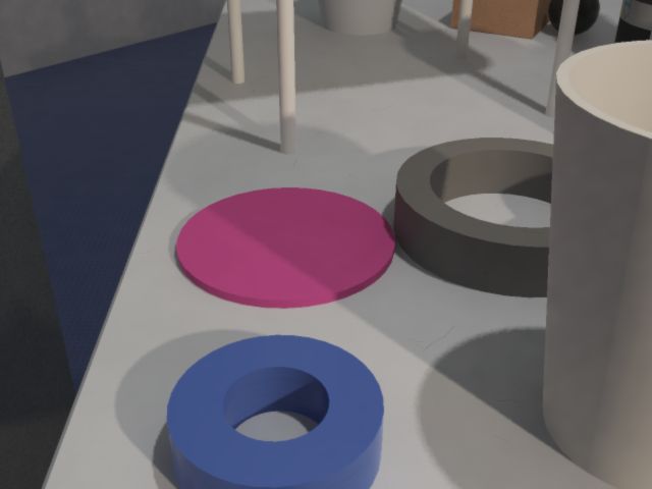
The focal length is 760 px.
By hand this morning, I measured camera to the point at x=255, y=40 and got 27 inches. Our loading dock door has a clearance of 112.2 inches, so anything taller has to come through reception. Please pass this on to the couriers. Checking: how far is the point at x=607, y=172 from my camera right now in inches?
7.8 inches

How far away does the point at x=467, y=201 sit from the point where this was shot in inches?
16.7 inches

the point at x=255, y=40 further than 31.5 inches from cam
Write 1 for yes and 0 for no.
0

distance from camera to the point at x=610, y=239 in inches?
8.1 inches

